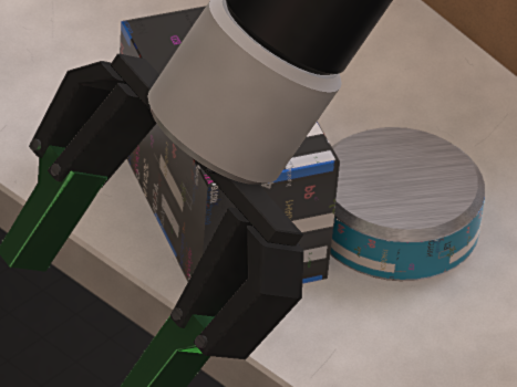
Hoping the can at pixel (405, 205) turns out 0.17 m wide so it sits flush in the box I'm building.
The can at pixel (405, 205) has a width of 0.07 m.
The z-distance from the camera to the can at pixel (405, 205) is 1.5 m.
